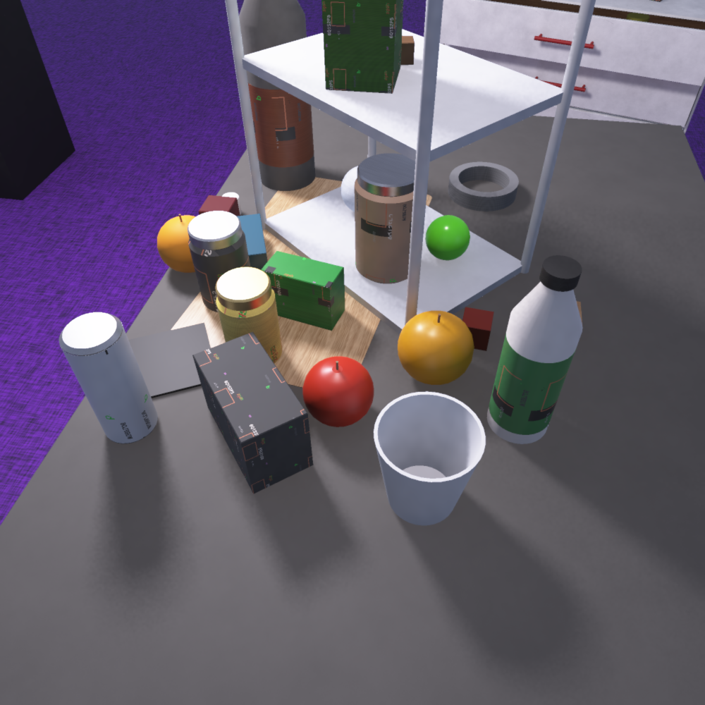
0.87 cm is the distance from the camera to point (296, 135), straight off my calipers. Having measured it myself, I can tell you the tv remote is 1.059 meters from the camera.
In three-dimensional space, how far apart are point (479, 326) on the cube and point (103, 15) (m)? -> around 4.223 meters
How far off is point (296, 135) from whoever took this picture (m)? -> 0.87 cm can't be right. It looks like about 0.867 meters.
